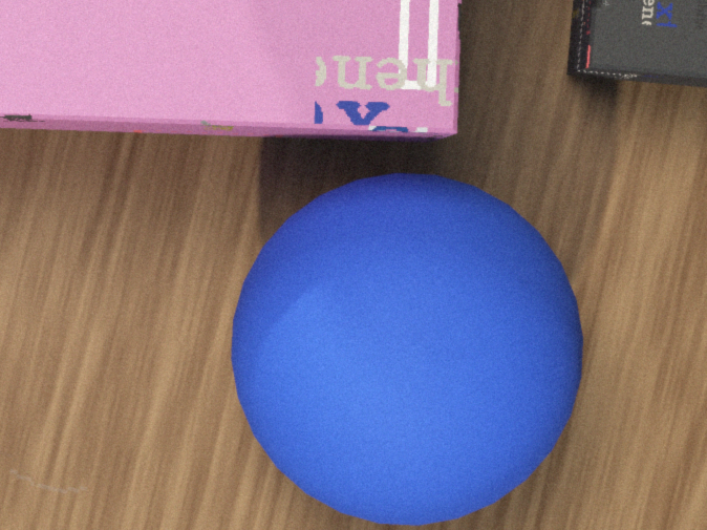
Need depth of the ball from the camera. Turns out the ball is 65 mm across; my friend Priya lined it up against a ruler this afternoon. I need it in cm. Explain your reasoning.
Real span = 6.5 cm (given)
Endpoints: (247, 416), (567, 281)
Apparent span = √((567 − 247)² + (416 − 281)²) = 347 px
Focal length ≈ 3860 px
Depth = focal length × real span / apparent span = 3860 × 6.5 / 347 = 72.3 cm
